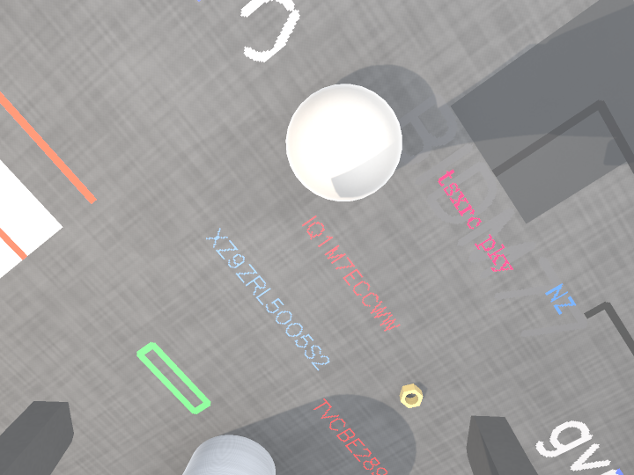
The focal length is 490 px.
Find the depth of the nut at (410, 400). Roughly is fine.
24 cm

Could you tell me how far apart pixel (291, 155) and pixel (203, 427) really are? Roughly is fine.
16 cm

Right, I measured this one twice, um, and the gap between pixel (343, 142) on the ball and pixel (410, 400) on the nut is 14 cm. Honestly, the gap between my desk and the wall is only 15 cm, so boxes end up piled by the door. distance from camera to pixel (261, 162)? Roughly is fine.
21 cm

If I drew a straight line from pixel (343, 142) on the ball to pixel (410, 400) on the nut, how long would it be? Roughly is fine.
14 cm

